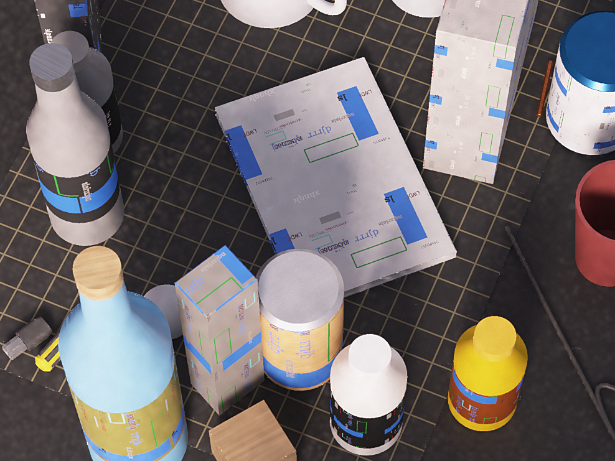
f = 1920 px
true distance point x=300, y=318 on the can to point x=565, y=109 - 0.3 metres.
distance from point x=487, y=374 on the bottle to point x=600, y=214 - 0.2 metres.
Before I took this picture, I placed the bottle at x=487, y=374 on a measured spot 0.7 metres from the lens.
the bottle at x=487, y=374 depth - 0.7 metres.
